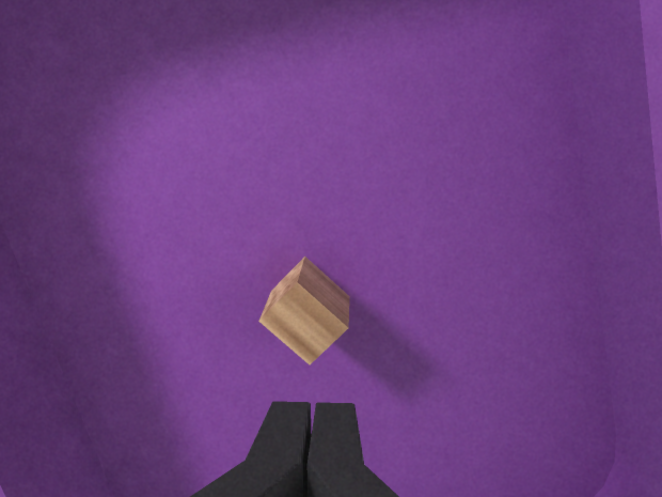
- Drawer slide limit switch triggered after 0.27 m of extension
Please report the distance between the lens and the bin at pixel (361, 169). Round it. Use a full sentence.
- The distance from the camera to the bin at pixel (361, 169) is 0.2 m.
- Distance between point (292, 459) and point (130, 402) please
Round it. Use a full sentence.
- Point (292, 459) and point (130, 402) are 0.15 m apart.
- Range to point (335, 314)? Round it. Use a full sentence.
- Relative to the camera, point (335, 314) sits at a depth of 0.19 m.
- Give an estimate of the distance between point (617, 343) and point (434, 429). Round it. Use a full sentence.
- The segment joining point (617, 343) and point (434, 429) has a length of 0.08 m.
